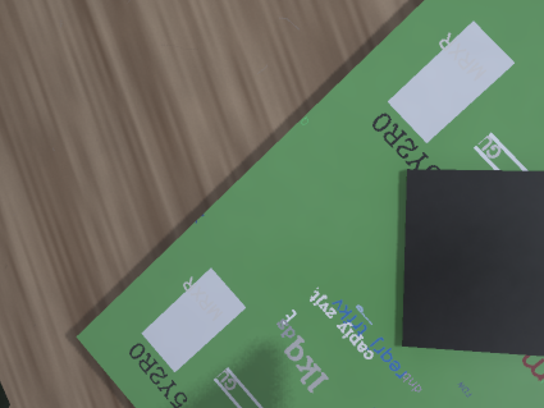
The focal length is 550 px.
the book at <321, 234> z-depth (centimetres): 18.7
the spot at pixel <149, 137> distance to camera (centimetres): 21.4
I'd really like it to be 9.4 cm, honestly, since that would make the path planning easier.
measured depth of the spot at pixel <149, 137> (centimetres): 21.4
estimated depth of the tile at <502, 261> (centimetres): 17.2
